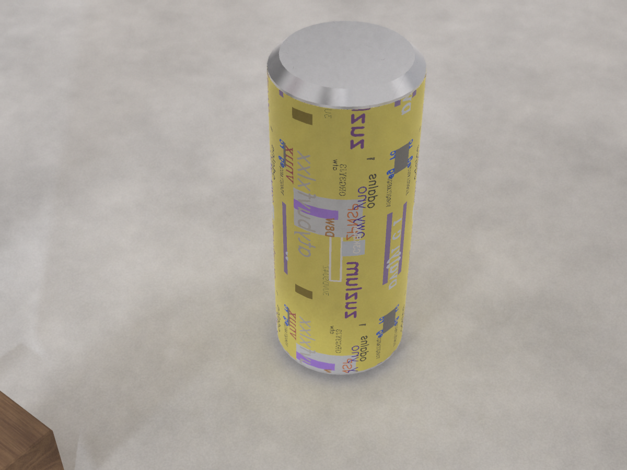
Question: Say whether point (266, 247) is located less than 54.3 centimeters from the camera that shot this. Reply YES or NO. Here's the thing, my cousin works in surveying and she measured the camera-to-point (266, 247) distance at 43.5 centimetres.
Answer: YES

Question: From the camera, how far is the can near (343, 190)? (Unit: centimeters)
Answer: 30.9 centimeters

